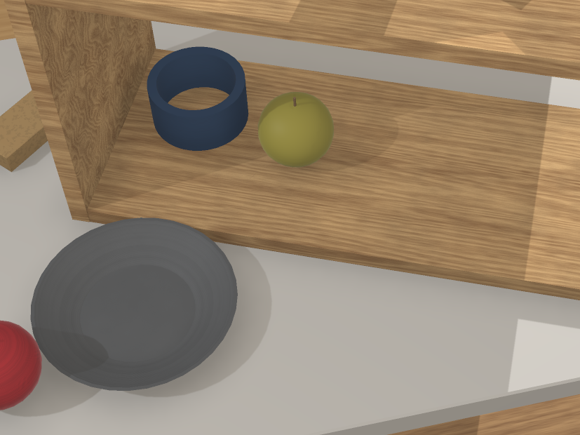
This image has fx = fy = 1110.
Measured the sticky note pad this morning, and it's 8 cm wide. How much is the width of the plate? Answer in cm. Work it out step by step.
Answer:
Depth: about 95.1 cm
Opposite edges: (32, 333), (234, 275)
Size in pixels = sqrt((234 - 32)^2 + (333 - 275)^2) = 210 px
True size = depth * size in pixels / focal length = 95.1 * 210 / 1110 = 18.0 cm
